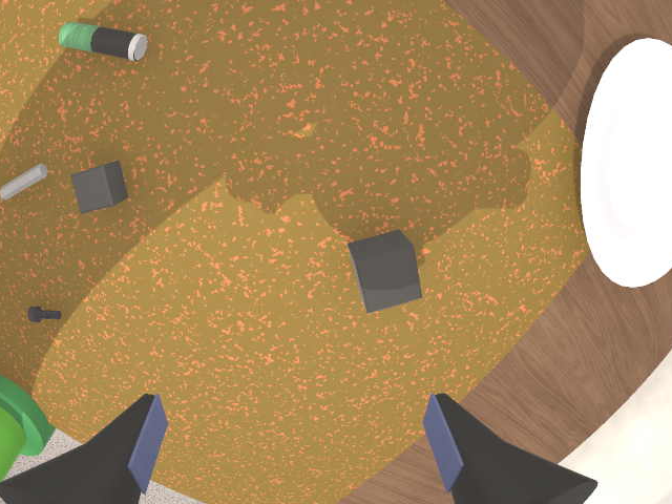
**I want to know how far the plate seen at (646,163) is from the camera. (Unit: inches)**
About 7.9 inches.

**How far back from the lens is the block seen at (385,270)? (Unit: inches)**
About 7 inches.

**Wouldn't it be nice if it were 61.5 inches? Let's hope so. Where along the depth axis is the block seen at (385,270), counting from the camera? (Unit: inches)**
About 7 inches.

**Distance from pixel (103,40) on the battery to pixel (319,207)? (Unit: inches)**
About 5.7 inches.

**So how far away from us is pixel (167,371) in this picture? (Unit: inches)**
About 8.8 inches.

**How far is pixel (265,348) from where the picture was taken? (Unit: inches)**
About 8.8 inches.

